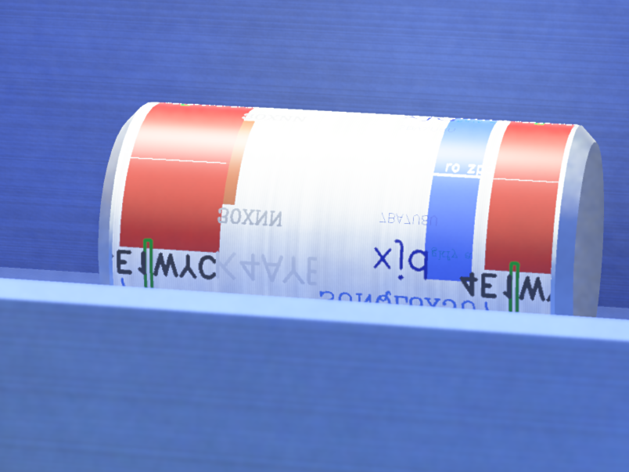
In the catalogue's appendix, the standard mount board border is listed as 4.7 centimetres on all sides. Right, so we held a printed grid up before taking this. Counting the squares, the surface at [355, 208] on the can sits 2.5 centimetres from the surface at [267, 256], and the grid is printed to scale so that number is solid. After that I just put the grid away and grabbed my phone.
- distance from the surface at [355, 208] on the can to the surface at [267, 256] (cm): 2.5
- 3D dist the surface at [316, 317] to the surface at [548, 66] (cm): 38.7
